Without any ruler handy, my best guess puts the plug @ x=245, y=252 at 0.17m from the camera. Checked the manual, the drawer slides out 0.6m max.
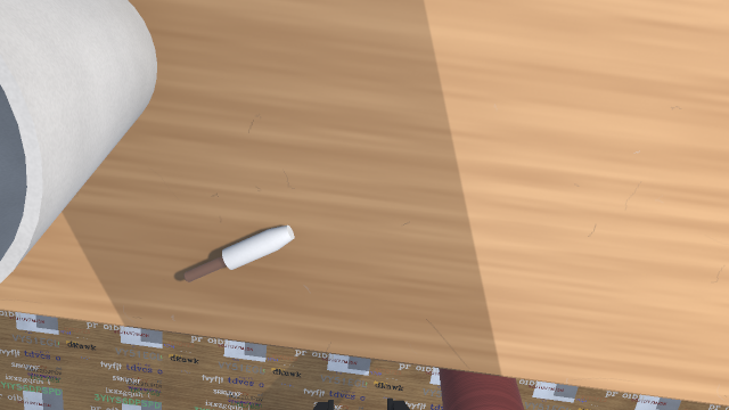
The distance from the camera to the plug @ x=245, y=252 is 0.22m.
